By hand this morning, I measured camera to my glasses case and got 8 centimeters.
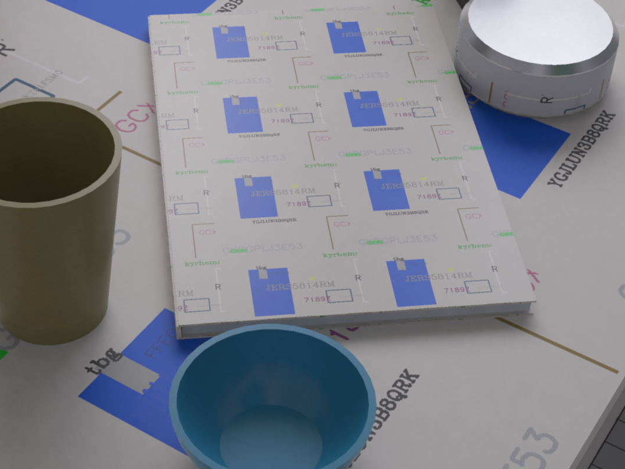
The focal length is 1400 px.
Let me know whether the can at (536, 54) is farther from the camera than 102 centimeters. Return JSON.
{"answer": false}
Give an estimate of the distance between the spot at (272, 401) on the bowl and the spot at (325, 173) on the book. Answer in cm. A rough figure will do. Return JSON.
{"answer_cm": 14}
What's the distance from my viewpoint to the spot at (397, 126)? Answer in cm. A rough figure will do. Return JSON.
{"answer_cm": 71}
